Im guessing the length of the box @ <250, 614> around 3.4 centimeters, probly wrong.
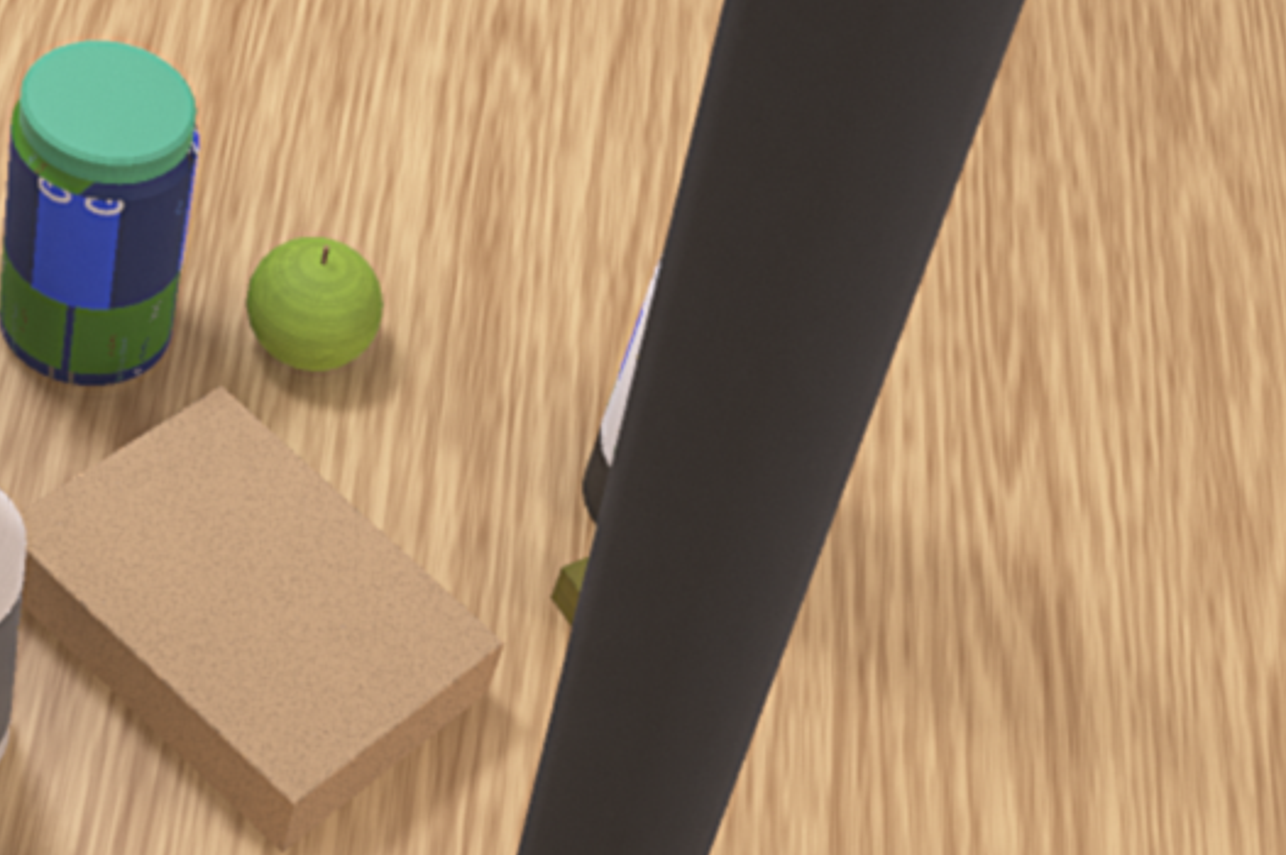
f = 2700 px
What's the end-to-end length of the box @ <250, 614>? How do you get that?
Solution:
Depth ~ 110.4 cm
Edges: (96, 464), (402, 756)
Size in the image = sqrt((402 - 96)**2 + (756 - 464)**2) = 423 px
Real size = depth * size in the image / focal length = 110.4 * 423 / 2700 = 17.3 cm
